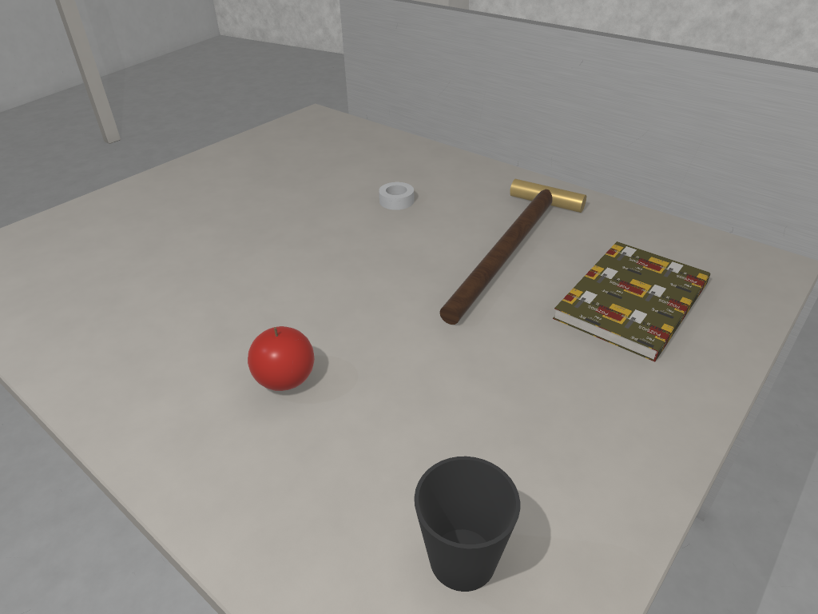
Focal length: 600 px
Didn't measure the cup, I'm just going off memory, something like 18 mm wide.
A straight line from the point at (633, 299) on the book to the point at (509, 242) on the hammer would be 173 mm long.
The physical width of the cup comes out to 70 mm.
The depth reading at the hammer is 789 mm.
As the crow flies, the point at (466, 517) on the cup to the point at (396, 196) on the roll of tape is 540 mm.
